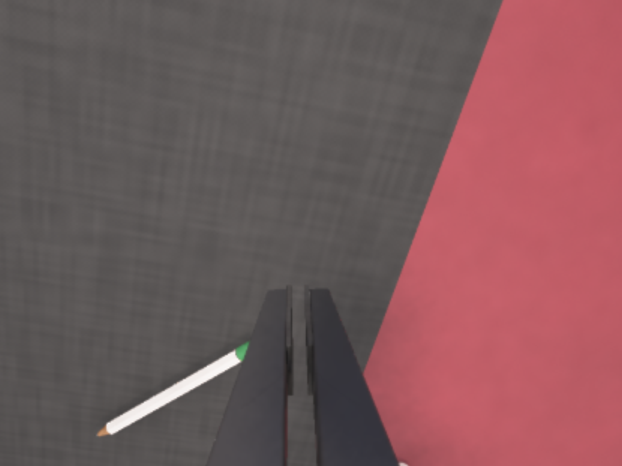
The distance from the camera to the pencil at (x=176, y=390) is 0.26m.
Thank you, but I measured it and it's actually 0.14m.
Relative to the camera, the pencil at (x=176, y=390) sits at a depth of 0.14m.
